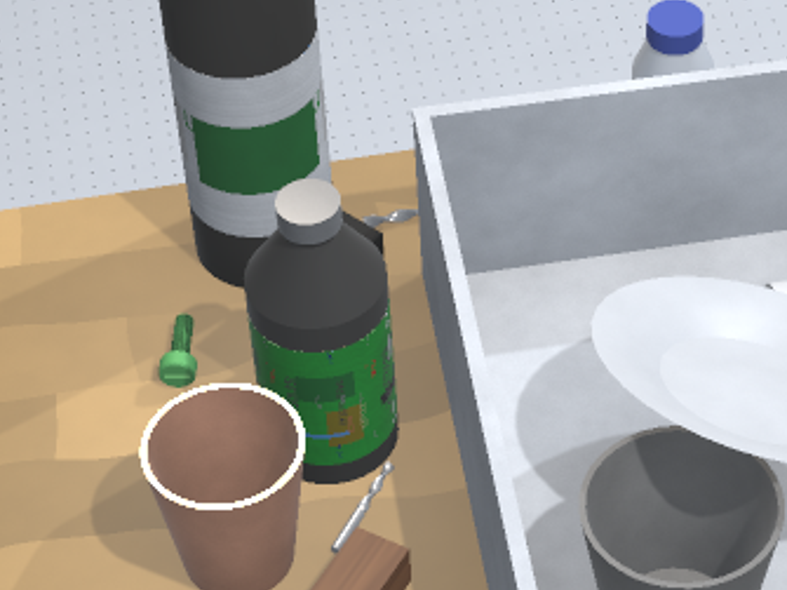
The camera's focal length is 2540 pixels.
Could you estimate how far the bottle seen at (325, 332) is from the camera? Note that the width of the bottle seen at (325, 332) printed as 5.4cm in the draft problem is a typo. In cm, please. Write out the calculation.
Physical size ≈ 6.5 cm
Opposite edges: (253, 337), (391, 325)
Size in pixels = √((391 - 253)² + (337 - 325)²) = 139 px
Distance = focal length · physical size / size in pixels = 2540 · 6.5 / 139 = 118.8 cm
